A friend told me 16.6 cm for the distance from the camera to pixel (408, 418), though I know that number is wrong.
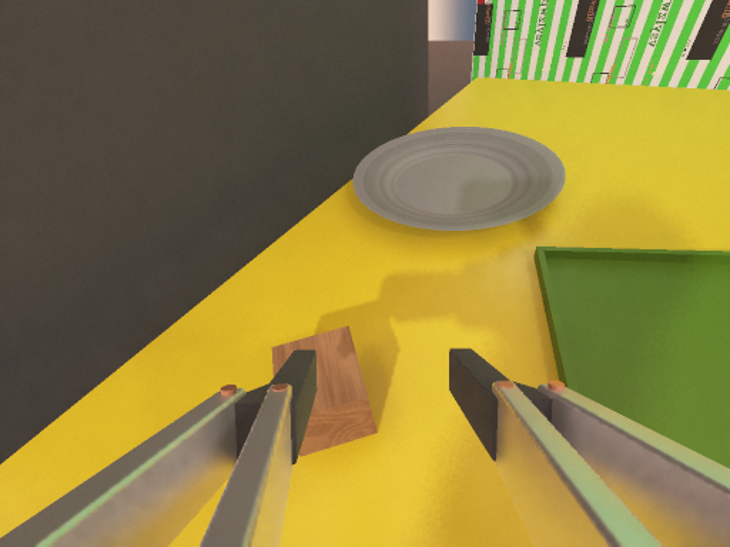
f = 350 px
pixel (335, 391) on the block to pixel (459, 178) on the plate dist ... 29.9 cm
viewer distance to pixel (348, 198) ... 40.2 cm
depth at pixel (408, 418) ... 21.3 cm
